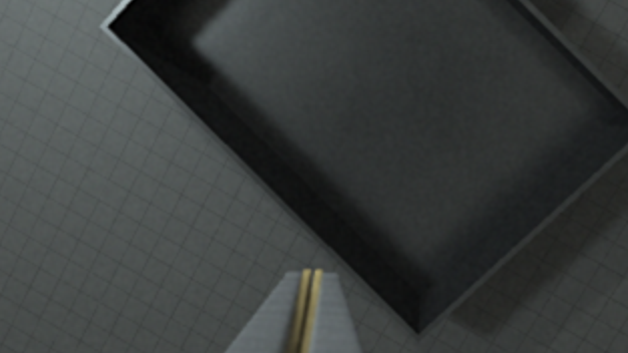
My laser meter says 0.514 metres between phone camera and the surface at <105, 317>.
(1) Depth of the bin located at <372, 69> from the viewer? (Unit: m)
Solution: 0.448 metres.
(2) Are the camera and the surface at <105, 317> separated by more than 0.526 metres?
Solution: Nope.
